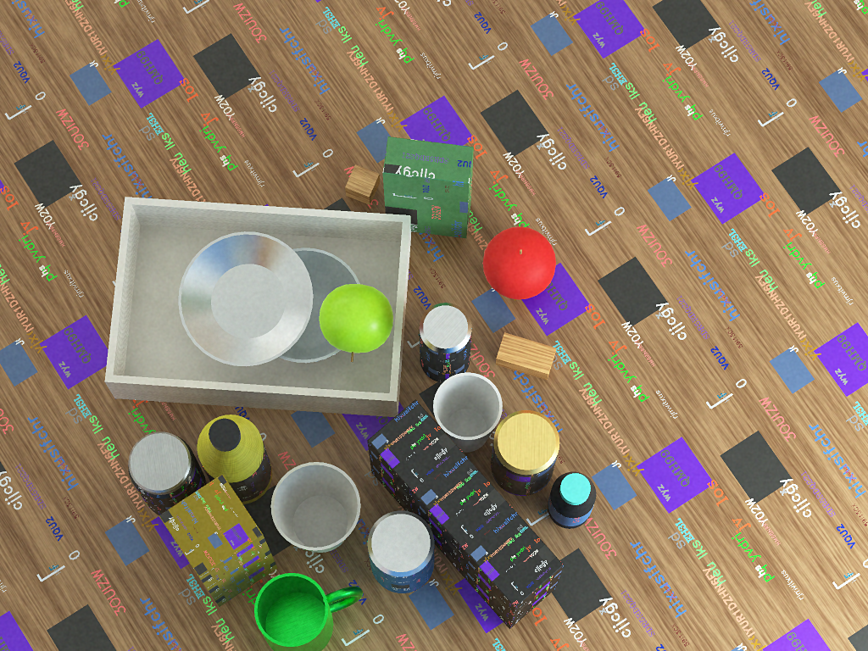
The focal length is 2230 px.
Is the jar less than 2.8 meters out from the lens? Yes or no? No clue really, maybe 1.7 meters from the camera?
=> Yes
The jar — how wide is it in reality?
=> 0.07 meters
